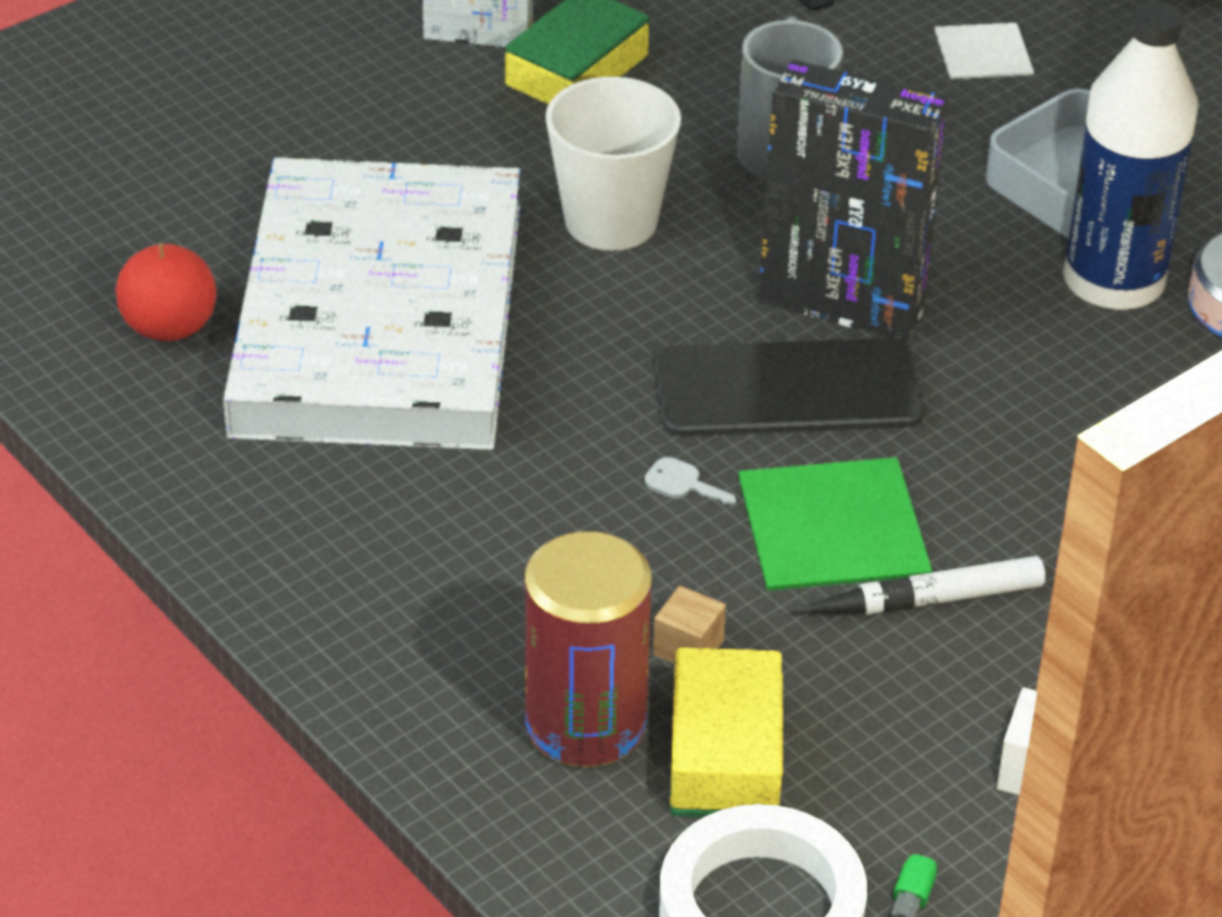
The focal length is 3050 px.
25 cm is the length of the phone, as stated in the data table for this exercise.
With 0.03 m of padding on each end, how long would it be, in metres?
0.31

